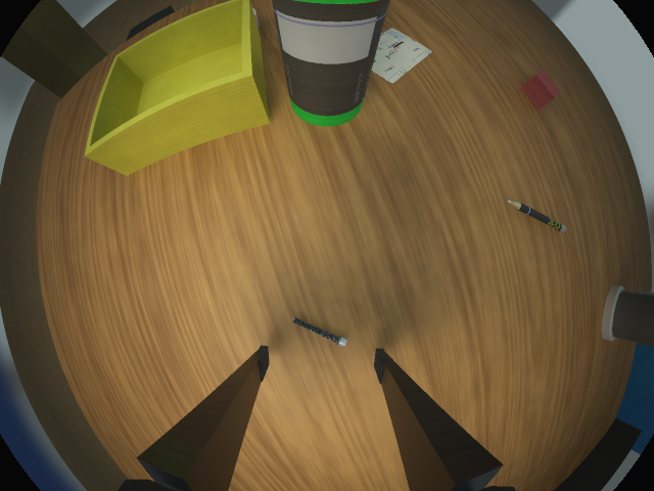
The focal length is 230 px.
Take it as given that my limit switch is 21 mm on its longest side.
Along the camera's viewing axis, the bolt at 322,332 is 151 mm out.
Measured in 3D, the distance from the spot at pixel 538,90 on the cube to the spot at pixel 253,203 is 346 mm.
